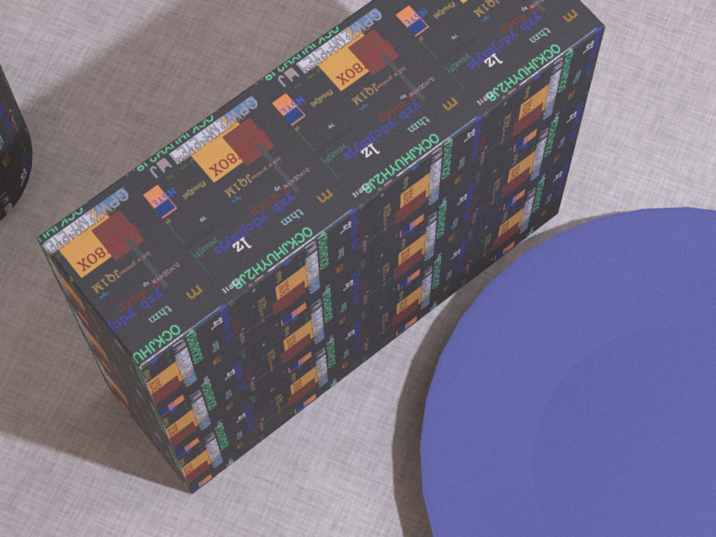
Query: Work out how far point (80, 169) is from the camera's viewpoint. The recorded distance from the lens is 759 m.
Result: That 759 m doesn't fit this picture. I'd estimate 759 millimetres.
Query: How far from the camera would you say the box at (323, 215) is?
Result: around 569 millimetres
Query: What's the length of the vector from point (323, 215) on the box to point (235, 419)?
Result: around 127 millimetres
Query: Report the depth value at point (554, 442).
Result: around 707 millimetres
